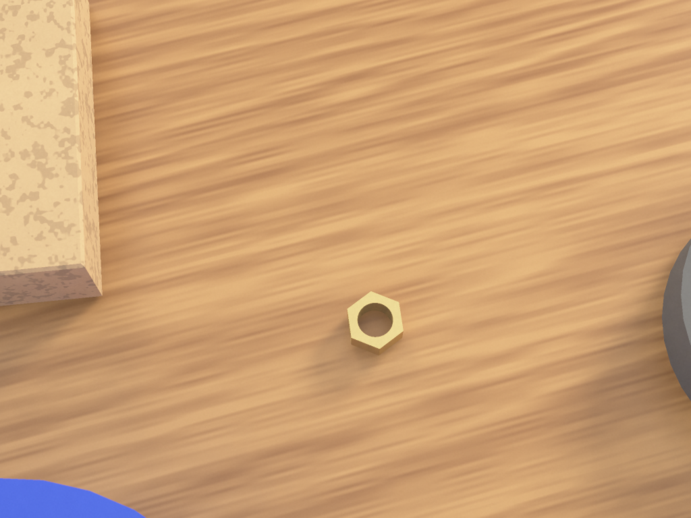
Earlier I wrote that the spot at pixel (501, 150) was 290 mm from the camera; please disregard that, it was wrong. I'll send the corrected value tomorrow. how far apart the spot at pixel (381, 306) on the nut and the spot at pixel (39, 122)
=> 95 mm
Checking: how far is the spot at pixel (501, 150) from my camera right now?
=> 335 mm
